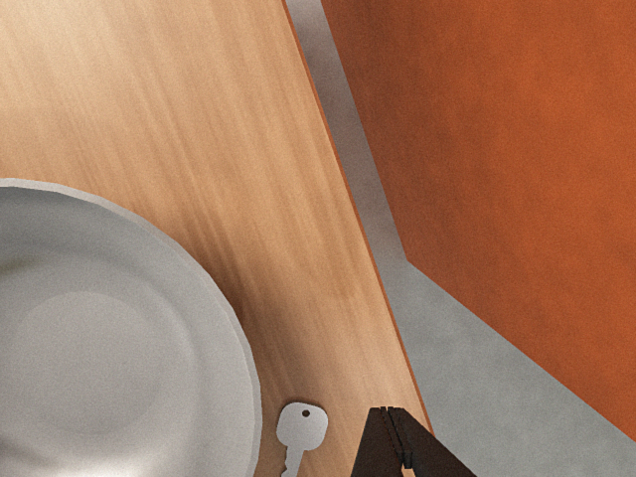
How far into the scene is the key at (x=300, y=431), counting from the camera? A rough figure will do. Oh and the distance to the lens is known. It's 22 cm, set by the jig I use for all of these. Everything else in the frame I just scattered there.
Seen from the camera, the key at (x=300, y=431) lies at a depth of 22 cm.
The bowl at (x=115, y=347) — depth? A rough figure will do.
The range from the camera to the bowl at (x=115, y=347) is 21 cm.
